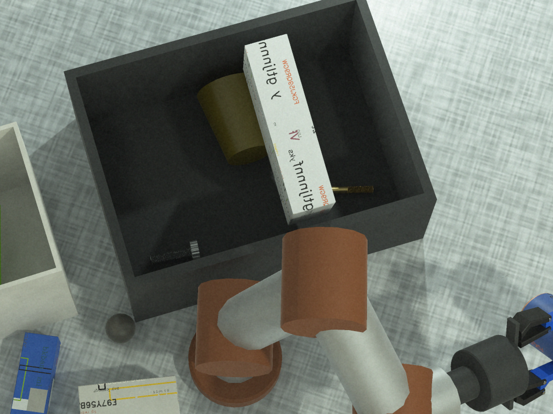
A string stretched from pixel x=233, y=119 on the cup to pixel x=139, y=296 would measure 0.3 m.
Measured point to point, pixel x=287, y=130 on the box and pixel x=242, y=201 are 0.2 m apart.
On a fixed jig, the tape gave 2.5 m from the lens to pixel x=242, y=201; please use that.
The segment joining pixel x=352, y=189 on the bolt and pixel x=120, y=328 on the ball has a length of 0.4 m.
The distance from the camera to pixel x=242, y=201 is 2.5 m.
